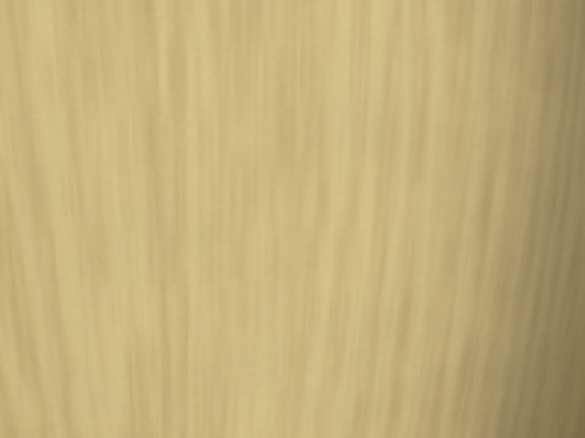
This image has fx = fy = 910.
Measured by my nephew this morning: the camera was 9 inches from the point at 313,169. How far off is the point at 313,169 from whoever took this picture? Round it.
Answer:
9 inches
